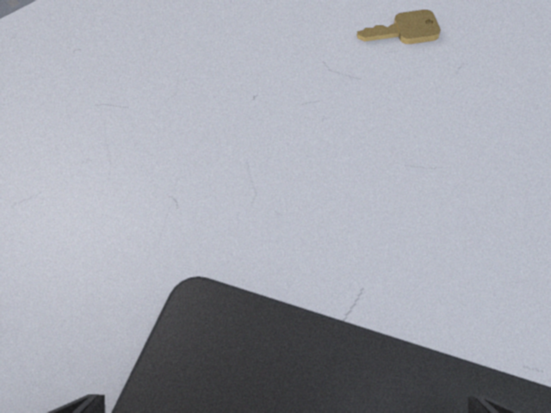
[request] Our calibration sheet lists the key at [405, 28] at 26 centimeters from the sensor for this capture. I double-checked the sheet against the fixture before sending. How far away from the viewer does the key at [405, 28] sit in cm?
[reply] 26 centimeters
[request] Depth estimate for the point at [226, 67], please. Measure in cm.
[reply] 26 centimeters
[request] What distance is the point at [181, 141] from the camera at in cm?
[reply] 23.7 centimeters
